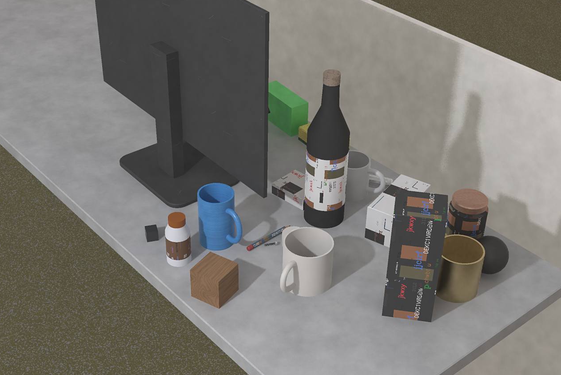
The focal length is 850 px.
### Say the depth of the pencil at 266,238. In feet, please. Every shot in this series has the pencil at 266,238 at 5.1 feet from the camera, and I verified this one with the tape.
It's 5.1 feet.

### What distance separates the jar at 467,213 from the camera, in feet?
It's 4.9 feet away.

